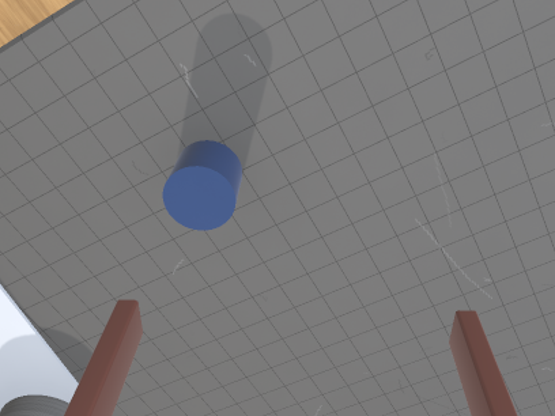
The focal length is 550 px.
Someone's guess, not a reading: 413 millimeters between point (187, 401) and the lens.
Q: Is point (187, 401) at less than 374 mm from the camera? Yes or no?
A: yes
